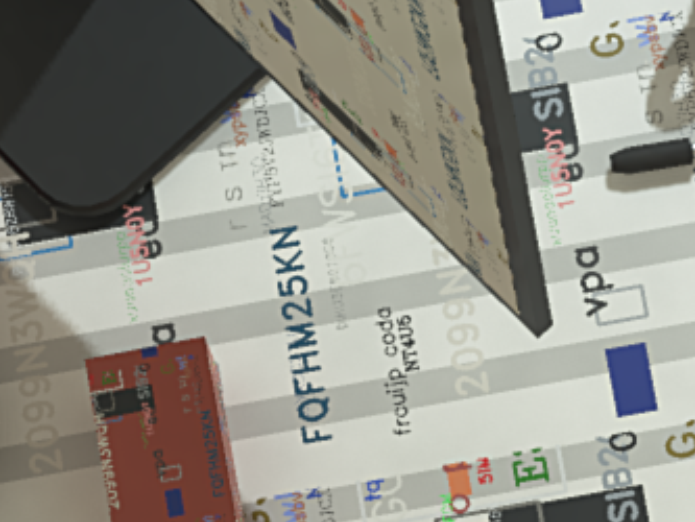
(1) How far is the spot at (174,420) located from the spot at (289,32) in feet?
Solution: Approx. 0.7 feet.
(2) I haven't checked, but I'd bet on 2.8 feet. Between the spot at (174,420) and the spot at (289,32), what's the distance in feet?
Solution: Approx. 0.7 feet.
